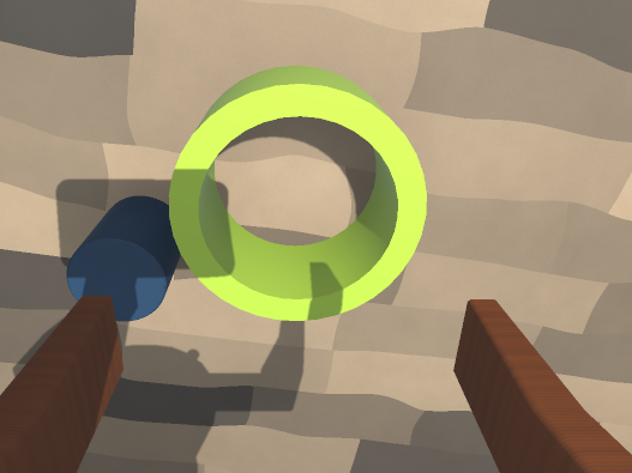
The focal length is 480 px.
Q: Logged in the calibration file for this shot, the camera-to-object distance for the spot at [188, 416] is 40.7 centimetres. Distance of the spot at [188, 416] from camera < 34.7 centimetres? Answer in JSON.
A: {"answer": false}
